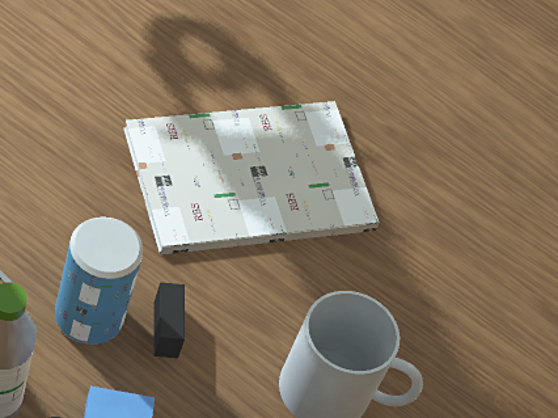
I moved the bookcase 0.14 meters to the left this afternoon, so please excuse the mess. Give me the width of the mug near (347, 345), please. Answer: 0.12 meters
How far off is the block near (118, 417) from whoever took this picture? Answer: 1.6 meters
